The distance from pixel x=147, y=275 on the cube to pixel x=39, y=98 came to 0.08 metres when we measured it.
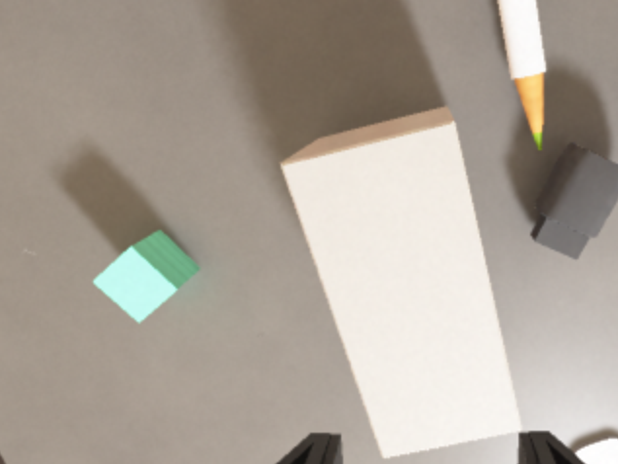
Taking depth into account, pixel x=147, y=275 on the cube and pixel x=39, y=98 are 0.08 metres apart.
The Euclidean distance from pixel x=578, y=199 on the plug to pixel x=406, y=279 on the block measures 0.08 metres.
